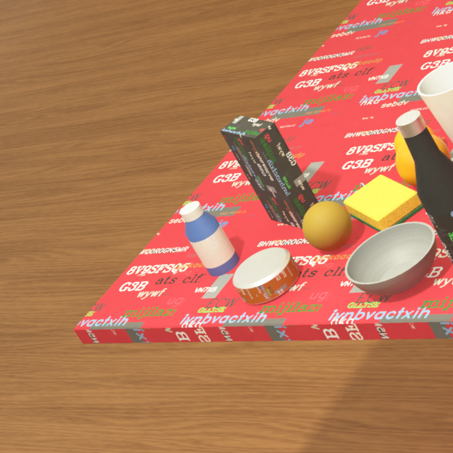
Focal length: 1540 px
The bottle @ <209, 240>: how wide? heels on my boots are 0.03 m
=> Roughly 0.05 m.
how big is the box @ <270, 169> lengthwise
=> Roughly 0.17 m.
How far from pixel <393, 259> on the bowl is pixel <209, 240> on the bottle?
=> Roughly 0.3 m.
